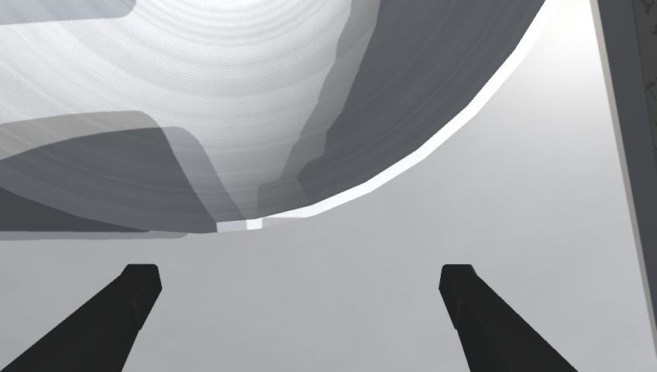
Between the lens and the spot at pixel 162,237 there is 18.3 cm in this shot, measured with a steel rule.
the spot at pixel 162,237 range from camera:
18.3 cm
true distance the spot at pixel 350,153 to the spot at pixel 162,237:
11.2 cm
